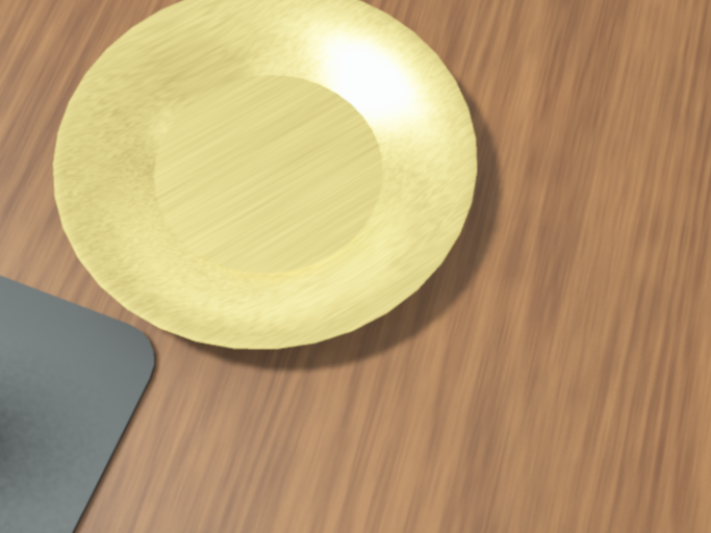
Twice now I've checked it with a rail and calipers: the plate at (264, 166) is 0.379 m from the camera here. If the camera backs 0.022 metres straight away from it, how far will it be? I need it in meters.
0.401 metres
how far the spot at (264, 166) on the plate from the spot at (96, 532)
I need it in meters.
0.135 metres
